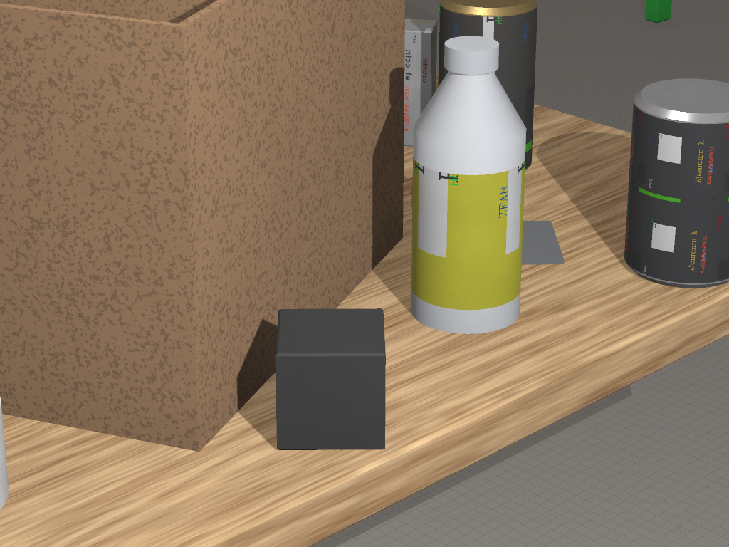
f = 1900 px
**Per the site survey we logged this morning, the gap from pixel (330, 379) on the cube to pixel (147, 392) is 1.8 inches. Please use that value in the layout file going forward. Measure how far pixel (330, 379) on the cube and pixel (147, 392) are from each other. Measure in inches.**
1.8 inches

